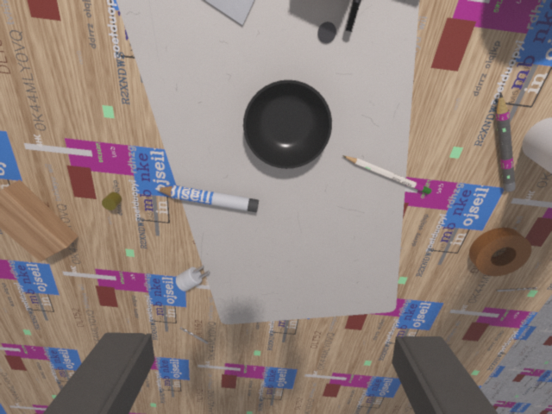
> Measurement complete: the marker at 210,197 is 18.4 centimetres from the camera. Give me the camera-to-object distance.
18.4 centimetres.
